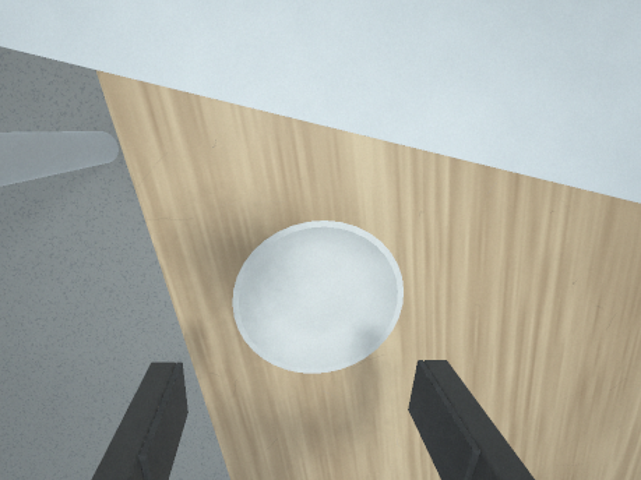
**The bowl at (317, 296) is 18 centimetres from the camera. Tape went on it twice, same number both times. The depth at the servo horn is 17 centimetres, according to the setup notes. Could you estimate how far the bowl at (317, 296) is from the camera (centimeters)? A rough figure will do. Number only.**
18

